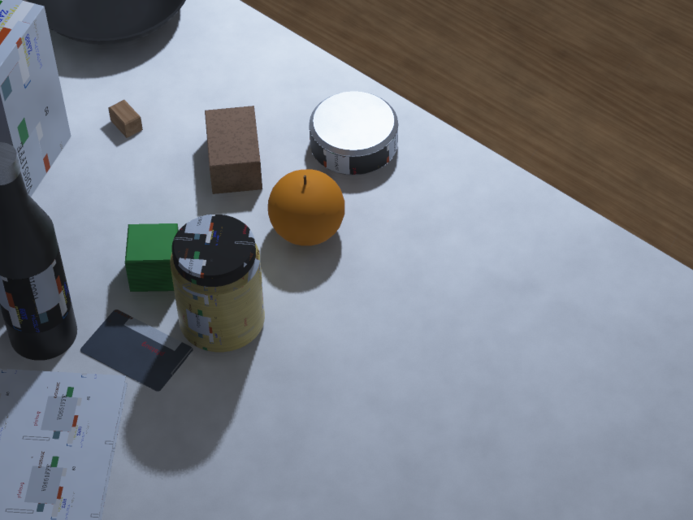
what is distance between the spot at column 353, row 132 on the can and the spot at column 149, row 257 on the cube ~0.24 m
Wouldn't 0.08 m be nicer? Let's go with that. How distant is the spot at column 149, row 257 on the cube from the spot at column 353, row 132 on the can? ~0.24 m
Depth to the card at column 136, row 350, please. ~1.44 m
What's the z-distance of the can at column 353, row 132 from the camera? ~1.55 m
